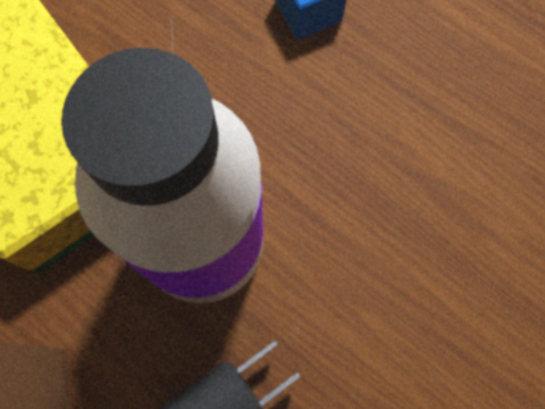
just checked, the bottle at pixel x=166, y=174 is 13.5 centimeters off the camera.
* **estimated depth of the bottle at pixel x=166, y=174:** 13.5 centimeters.
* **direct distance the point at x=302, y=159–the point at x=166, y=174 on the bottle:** 16 centimeters.
